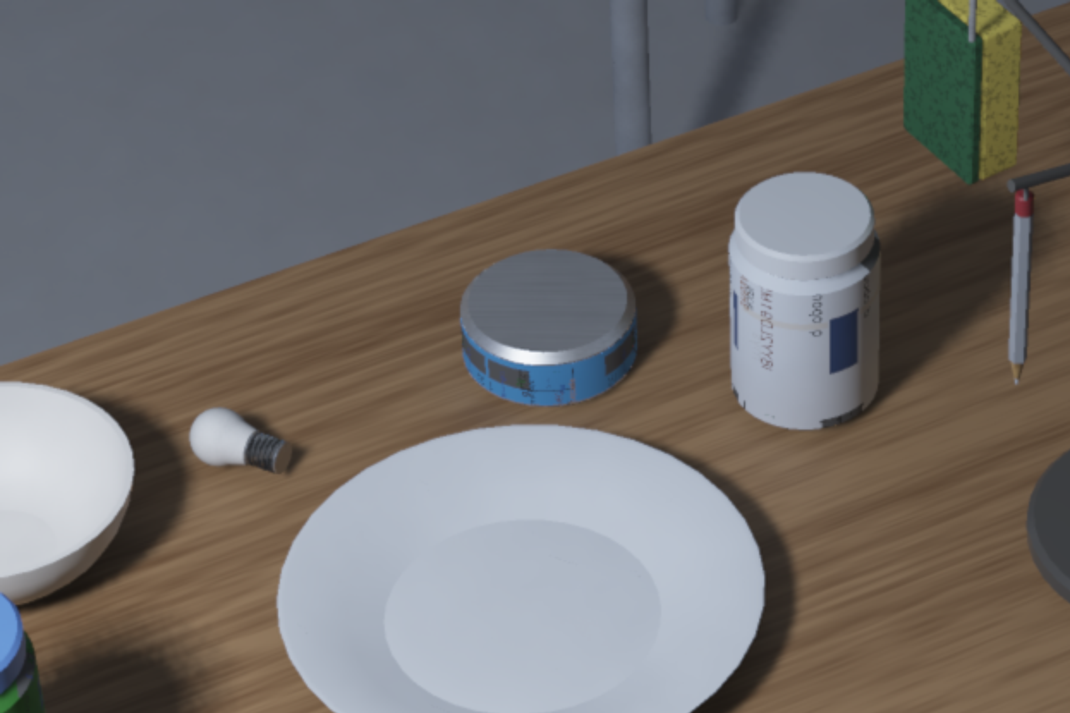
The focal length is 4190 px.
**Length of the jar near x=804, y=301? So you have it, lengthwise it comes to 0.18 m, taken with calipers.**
According to the information above, 0.18 m.

